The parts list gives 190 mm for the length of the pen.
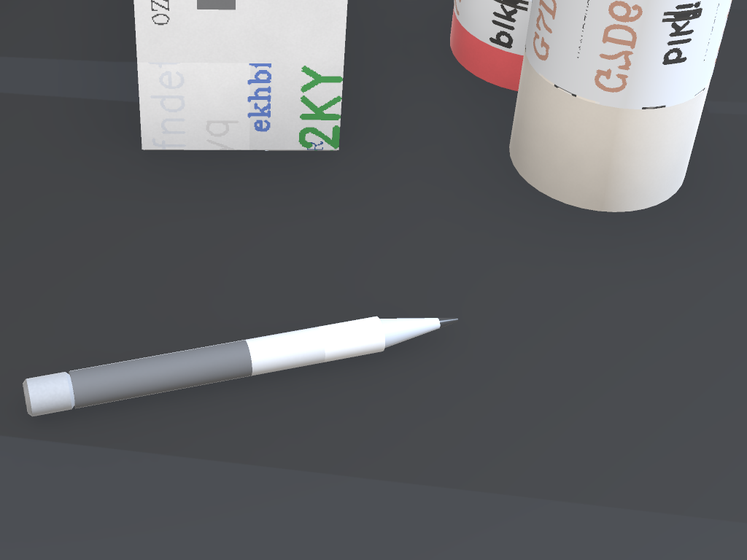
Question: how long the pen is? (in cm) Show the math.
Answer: Actual size = 19.0 cm (from the question)
So the length is 19.0 cm.
